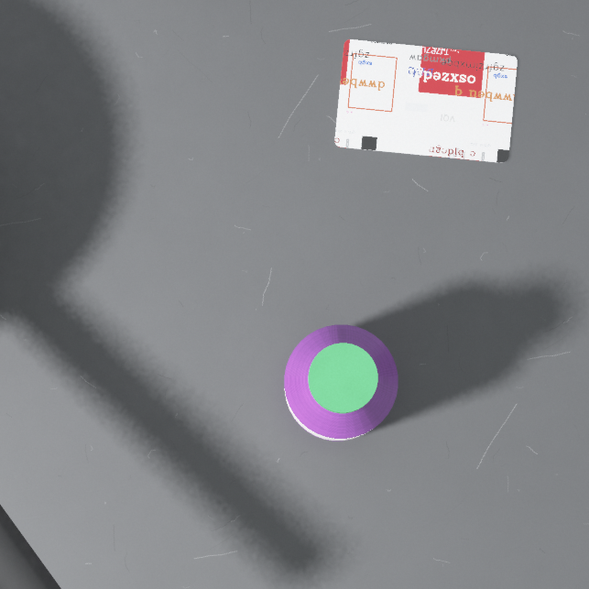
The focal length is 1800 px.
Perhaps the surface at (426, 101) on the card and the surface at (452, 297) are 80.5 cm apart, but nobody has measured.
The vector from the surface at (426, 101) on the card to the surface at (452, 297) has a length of 9.8 cm.
